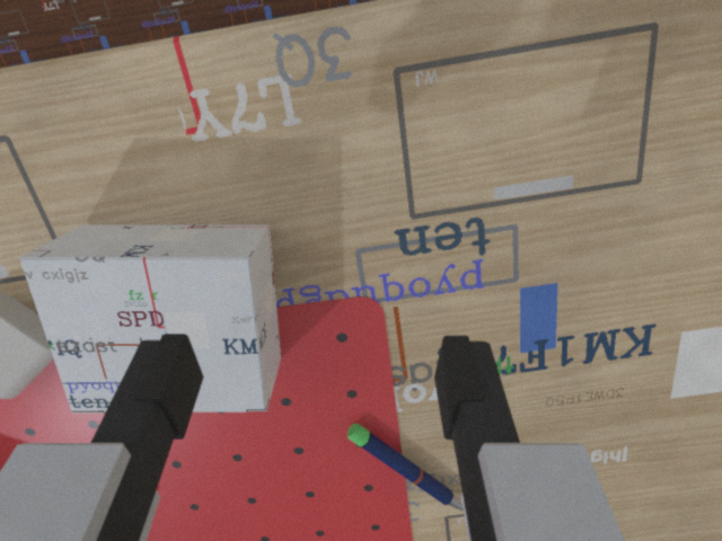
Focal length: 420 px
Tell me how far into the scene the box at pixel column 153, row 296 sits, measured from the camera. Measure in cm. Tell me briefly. About 15.6cm from the camera.
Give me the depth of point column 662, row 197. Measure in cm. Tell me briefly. The depth is 18.7cm.
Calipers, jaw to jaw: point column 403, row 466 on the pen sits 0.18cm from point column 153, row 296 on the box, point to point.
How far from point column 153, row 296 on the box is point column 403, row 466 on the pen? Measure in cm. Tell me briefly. Roughly 16.2cm. The 0.18cm figure must have the wrong number or unit.
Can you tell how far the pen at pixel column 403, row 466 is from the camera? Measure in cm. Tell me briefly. Maybe 23.6cm.
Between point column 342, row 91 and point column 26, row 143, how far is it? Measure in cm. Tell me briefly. Roughly 13.1cm in a straight line.
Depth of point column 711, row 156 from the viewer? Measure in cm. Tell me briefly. Roughly 18cm.
